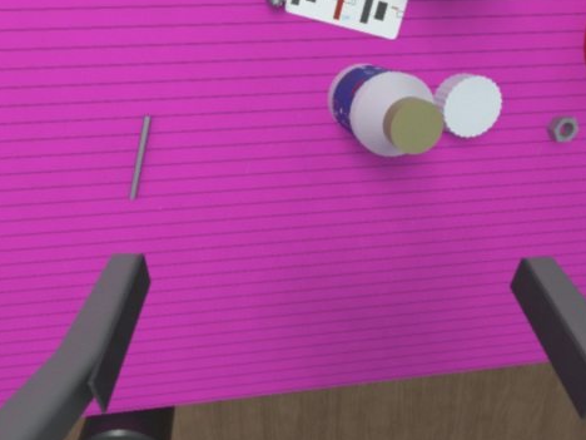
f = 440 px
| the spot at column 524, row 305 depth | 10.1 centimeters |
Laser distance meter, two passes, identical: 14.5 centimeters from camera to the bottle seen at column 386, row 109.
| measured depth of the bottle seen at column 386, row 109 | 14.5 centimeters |
